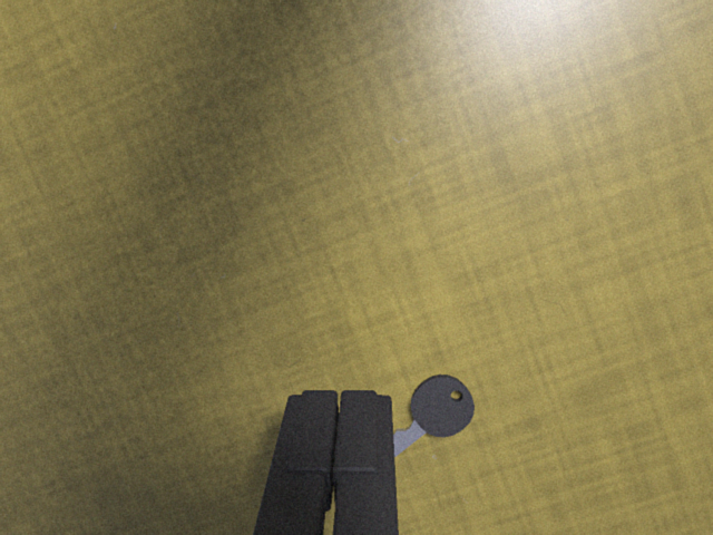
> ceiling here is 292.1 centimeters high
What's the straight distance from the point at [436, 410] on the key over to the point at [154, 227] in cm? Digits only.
11.2
